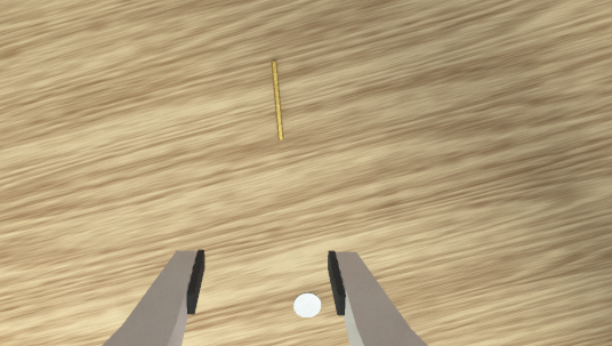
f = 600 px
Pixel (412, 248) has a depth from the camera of 478 mm.
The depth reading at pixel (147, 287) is 470 mm.
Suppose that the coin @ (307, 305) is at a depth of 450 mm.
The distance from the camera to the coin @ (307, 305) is 450 mm.
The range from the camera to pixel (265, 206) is 426 mm.
